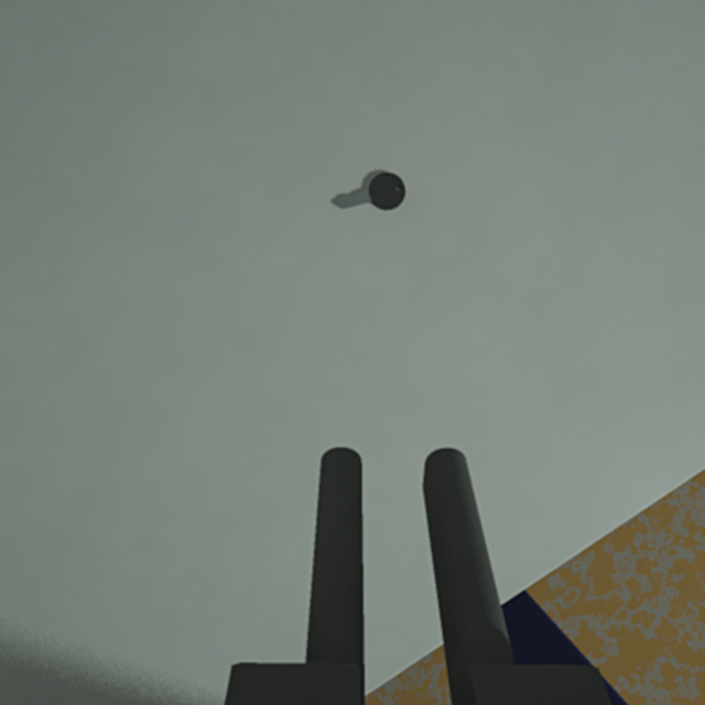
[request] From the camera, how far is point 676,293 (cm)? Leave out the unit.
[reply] 36.5
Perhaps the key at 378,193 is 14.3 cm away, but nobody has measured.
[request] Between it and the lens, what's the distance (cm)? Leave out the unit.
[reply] 34.9
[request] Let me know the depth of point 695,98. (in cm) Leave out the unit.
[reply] 36.6
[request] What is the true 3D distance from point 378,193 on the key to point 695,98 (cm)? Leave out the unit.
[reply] 21.9
